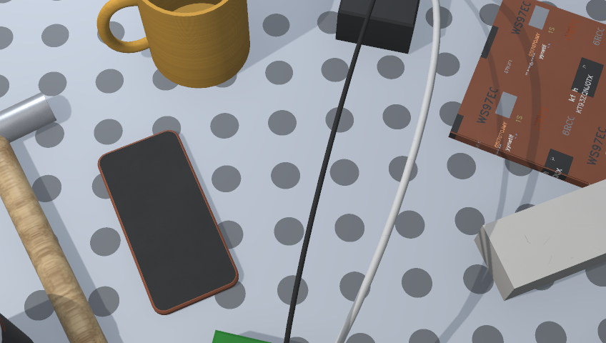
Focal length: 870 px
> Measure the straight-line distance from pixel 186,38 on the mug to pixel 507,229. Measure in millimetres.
293 millimeters.
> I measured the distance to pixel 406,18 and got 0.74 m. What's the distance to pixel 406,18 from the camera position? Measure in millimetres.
740 millimeters.
